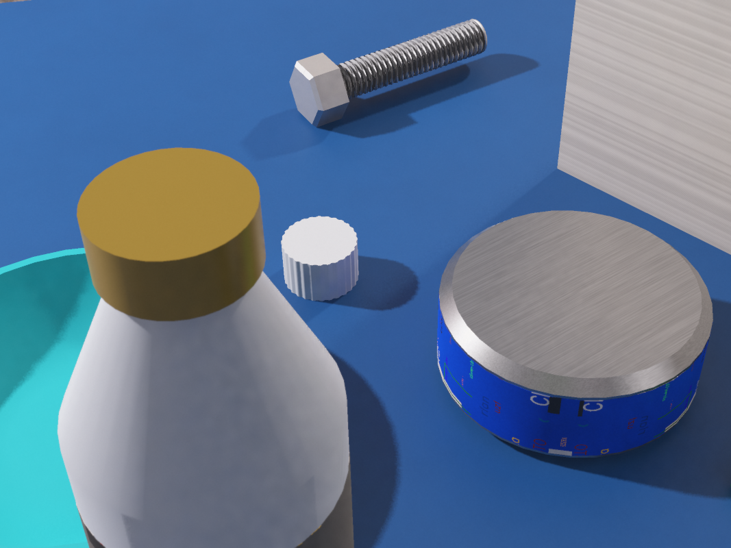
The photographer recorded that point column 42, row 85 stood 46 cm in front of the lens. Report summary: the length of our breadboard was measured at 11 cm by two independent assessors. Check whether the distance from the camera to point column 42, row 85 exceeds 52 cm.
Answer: no
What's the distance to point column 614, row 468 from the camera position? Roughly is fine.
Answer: 31 cm
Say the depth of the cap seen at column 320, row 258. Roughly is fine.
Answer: 36 cm
